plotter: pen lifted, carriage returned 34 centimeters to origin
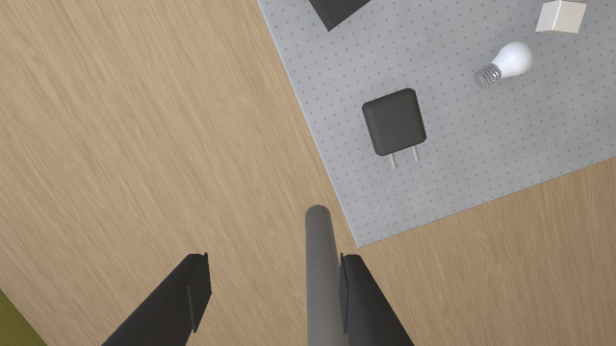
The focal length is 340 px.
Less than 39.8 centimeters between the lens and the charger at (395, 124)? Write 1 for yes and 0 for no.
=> 1
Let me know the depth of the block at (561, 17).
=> 23.7 centimeters
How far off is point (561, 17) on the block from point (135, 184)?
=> 119.4 centimeters
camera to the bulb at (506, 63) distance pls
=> 24.5 centimeters
